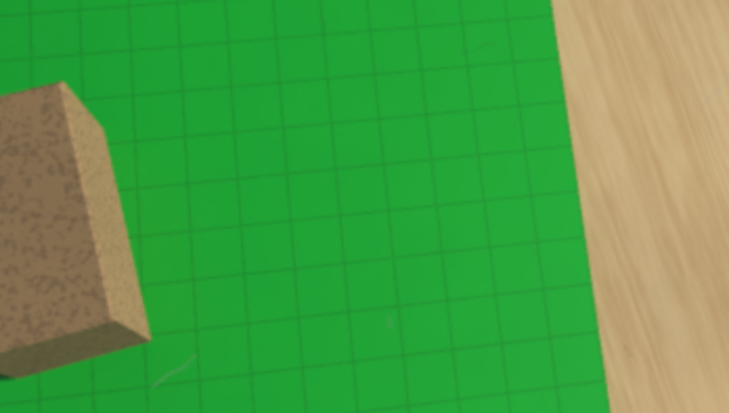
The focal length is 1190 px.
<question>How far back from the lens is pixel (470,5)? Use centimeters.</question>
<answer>35</answer>
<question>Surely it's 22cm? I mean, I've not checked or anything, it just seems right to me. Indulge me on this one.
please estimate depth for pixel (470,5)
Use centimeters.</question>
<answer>35</answer>
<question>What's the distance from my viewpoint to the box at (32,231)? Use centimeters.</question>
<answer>29</answer>
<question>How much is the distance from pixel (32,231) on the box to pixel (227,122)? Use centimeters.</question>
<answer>7</answer>
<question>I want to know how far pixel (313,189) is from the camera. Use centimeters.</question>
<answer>34</answer>
